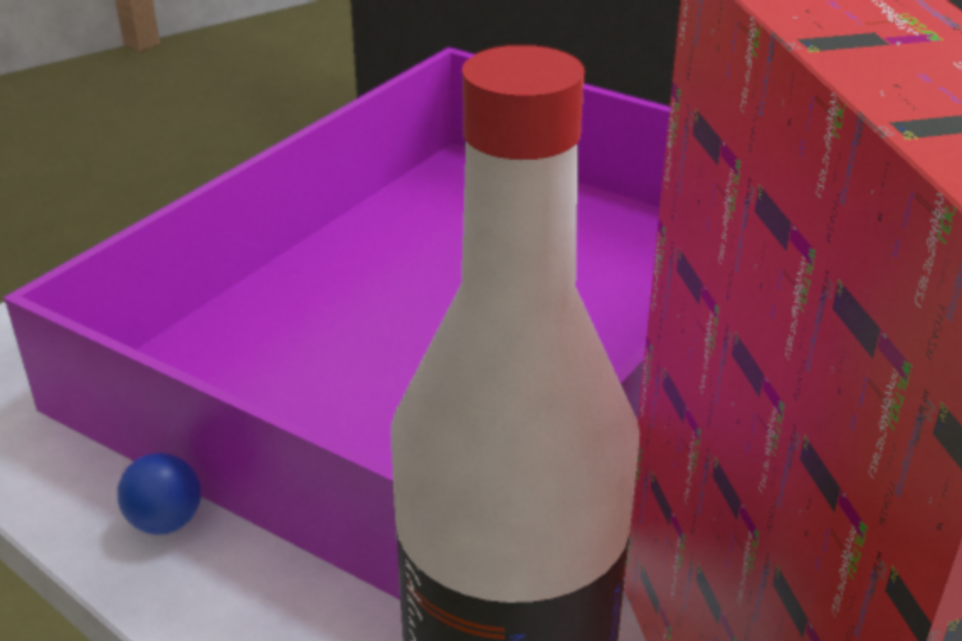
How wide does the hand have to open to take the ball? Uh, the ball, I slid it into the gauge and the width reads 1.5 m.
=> I think there's been a mix-up: it looks like 1.5 inches, not 1.5 m.
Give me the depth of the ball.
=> about 22.5 inches
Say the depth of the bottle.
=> about 13.3 inches
